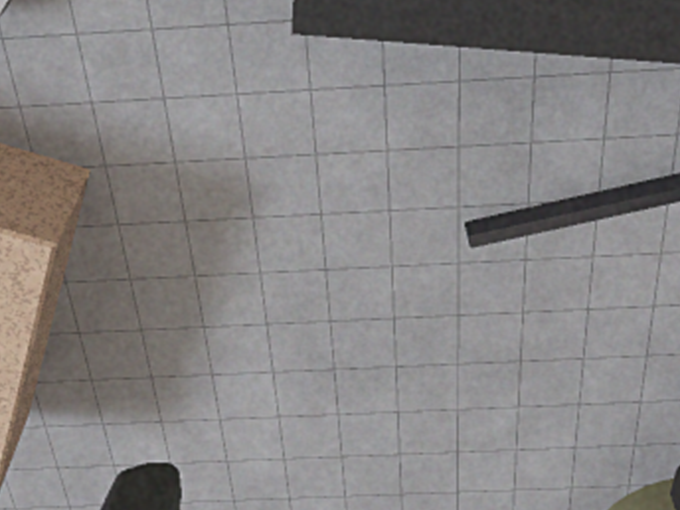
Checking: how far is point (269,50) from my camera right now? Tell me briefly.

Somewhere near 188 millimetres.

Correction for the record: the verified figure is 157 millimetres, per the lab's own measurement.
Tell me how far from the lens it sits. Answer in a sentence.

I'll go with the given 157 millimetres.

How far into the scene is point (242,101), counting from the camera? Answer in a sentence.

It's 162 millimetres away.

